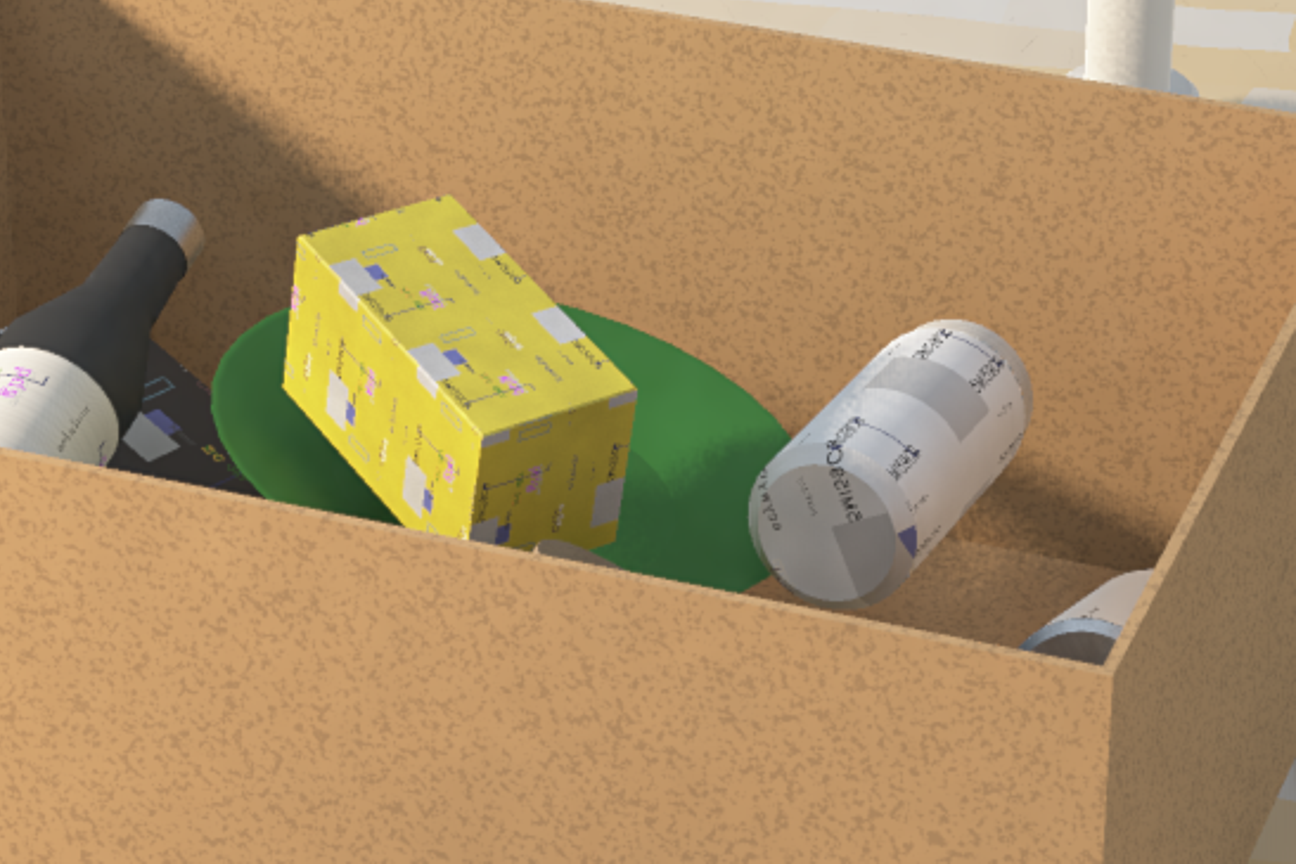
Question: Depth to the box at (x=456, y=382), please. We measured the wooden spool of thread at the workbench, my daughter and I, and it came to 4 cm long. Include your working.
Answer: Actual size ≈ 15.5 cm
Opposite edges: (308, 235), (603, 543)
Size in pixels = √((603 − 308)² + (543 − 235)²) = 426 px
Focal length ≈ 4990 px
Depth = focal length × actual size / size in pixels = 4990 × 15.5 / 426 = 181.6 cm
